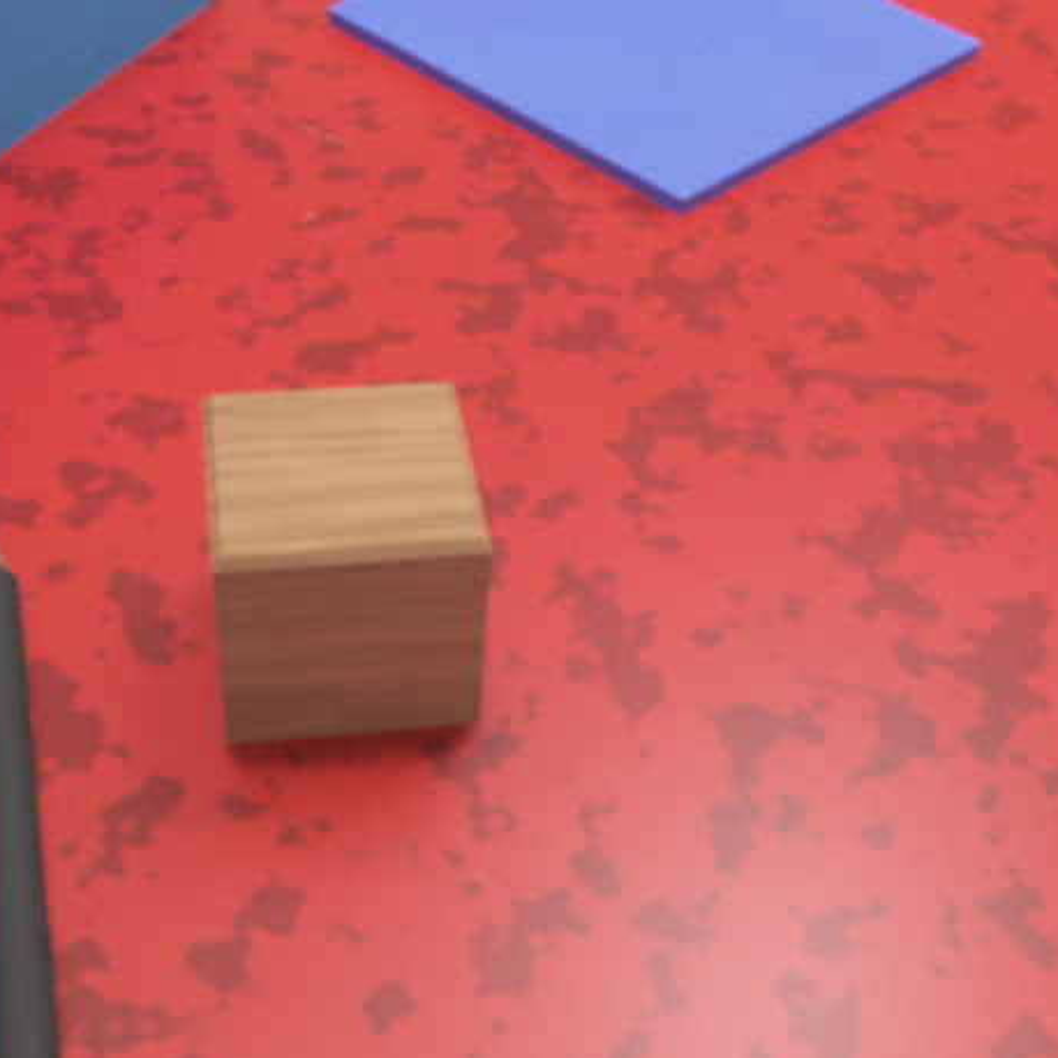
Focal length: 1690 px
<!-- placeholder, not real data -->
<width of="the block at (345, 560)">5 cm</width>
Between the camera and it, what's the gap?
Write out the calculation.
Physical span ≈ 3.5 cm
Endpoints: (213, 570), (490, 551)
Span in the image = √((490 − 213)² + (570 − 551)²) = 278 px
Depth = focal length × physical span / span in the image = 1690 × 3.5 / 278 = 21.3 cm
